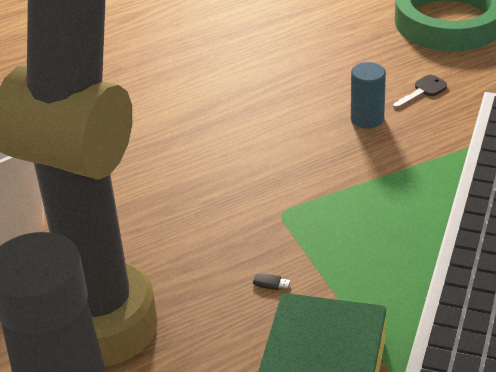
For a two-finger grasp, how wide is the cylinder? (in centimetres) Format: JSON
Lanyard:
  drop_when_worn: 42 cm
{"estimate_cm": 2.7}

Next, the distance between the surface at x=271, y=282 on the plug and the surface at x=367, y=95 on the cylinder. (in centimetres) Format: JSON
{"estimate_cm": 19.7}

